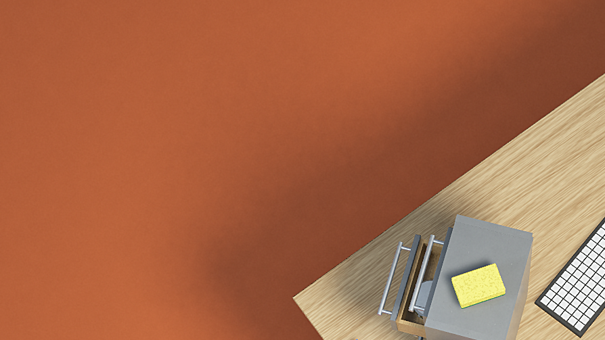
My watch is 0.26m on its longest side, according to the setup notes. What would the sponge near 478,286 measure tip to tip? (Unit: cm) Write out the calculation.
Distance from the camera ~ 259.2 cm
Edges: (456, 293), (501, 278)
Size in pixels = sqrt((501 - 456)**2 + (293 - 278)**2) = 47 px
Focal length ~ 1330 px
Physical size = distance from the camera * size in pixels / focal length = 259.2 * 47 / 1330 = 9.2 cm
